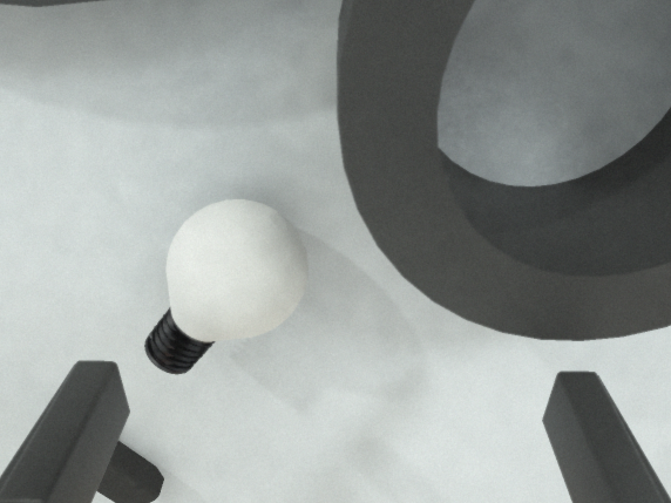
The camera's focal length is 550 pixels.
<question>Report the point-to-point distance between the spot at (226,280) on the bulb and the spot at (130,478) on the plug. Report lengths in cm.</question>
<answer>12.3 centimetres</answer>
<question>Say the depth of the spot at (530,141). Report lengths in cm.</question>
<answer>15.5 centimetres</answer>
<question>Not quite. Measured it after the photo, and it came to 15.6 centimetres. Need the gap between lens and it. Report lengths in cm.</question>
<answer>15.6 centimetres</answer>
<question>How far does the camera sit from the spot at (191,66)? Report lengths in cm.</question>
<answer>14.6 centimetres</answer>
